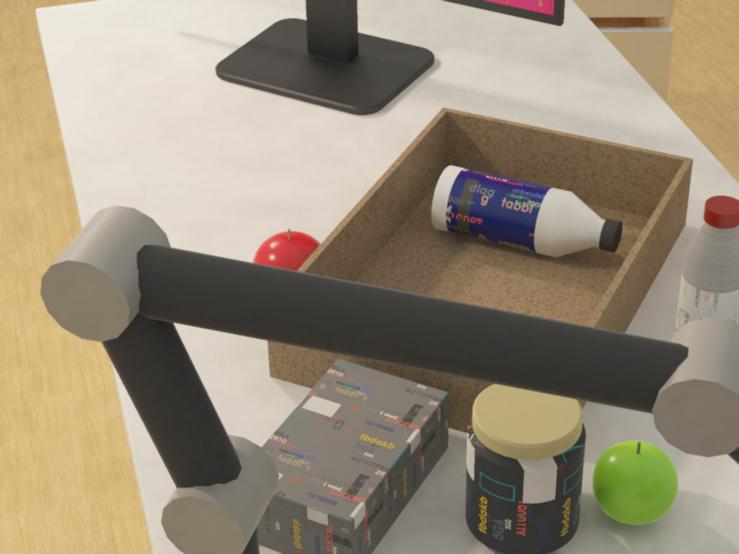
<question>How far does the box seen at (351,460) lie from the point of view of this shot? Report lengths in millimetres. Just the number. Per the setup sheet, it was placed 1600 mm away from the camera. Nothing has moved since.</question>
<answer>1600</answer>
